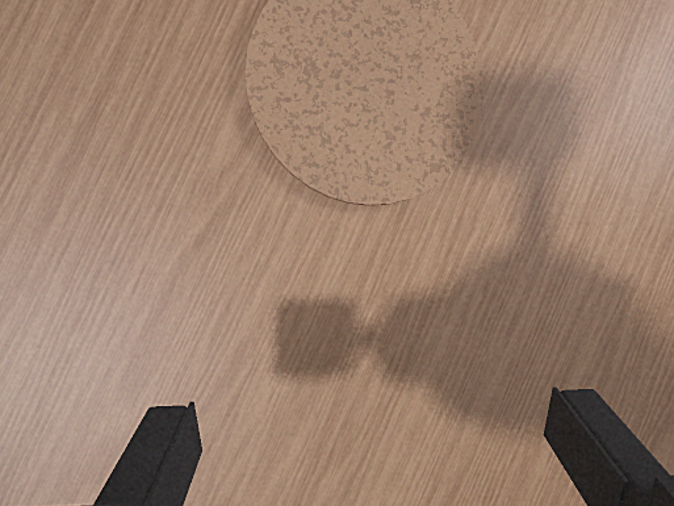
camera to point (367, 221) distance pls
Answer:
18.2 cm
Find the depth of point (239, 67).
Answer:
17.5 cm
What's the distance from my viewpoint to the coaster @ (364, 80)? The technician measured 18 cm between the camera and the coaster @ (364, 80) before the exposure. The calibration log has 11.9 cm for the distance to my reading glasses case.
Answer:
18 cm
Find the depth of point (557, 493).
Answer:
19.6 cm
